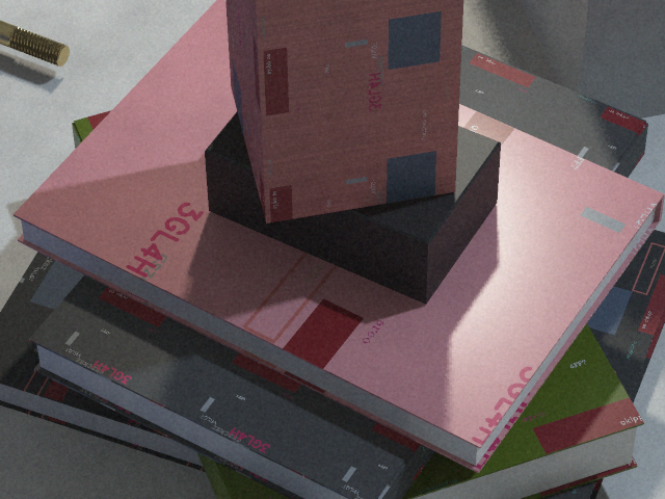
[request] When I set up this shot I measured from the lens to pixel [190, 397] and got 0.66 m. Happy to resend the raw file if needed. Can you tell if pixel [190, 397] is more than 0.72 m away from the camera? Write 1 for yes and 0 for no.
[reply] 0
